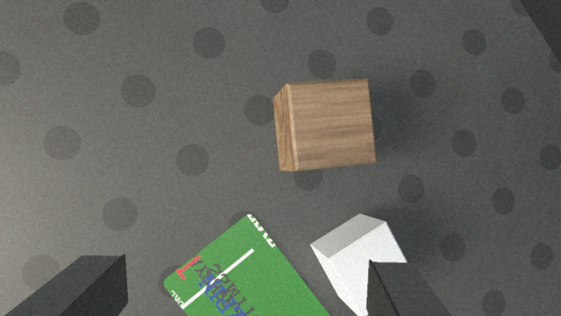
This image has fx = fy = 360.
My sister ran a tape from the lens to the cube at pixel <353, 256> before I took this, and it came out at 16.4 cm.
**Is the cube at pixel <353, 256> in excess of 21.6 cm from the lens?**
no

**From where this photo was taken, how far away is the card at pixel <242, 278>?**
18.6 cm.

